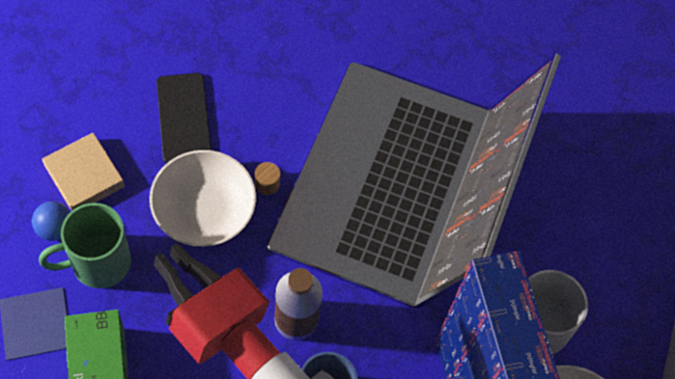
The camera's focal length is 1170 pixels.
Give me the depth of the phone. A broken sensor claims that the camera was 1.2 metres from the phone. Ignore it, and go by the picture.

around 1.68 metres

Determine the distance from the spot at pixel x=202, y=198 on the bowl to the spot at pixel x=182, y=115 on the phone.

around 0.13 metres

